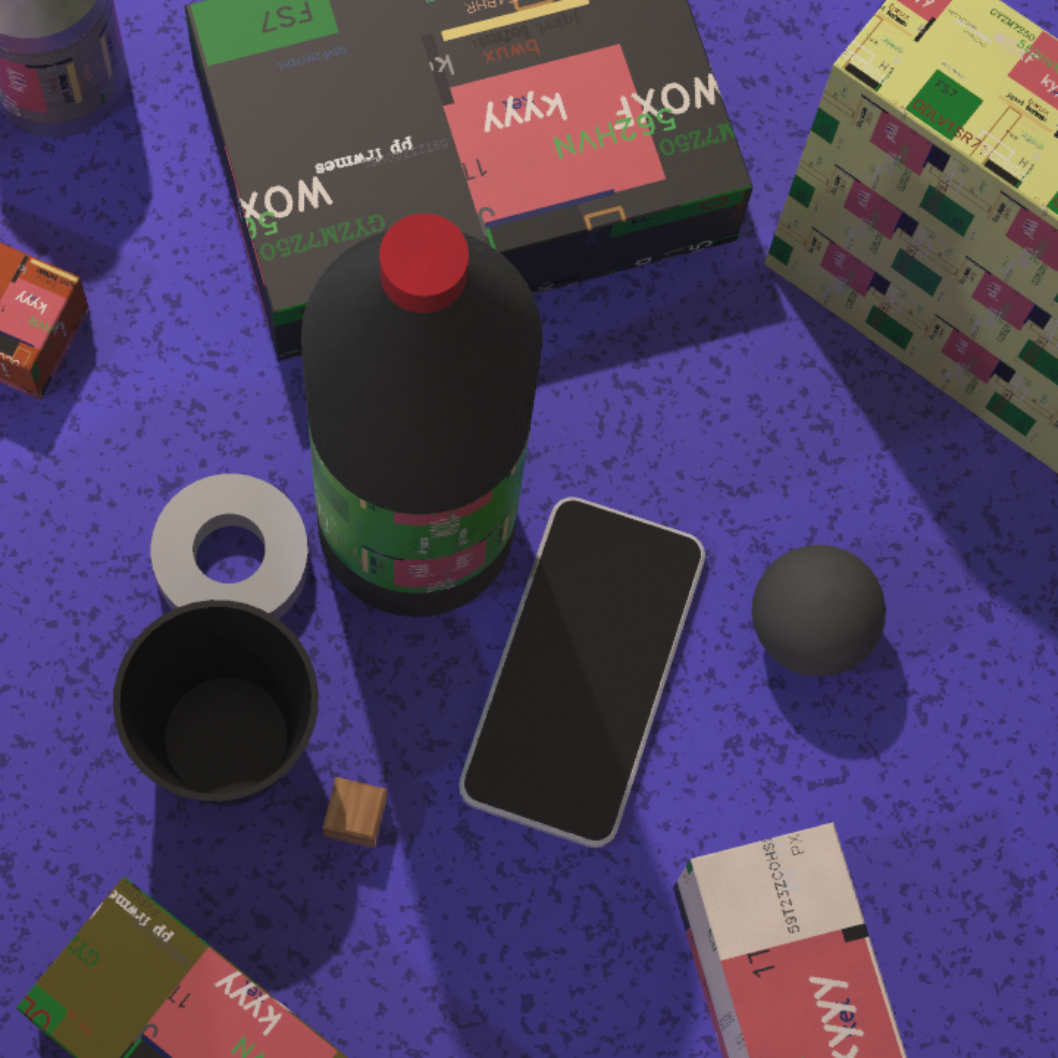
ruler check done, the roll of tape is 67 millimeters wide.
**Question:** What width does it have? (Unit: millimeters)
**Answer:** 67 millimeters

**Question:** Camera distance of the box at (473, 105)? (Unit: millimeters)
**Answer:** roughly 1182 millimeters

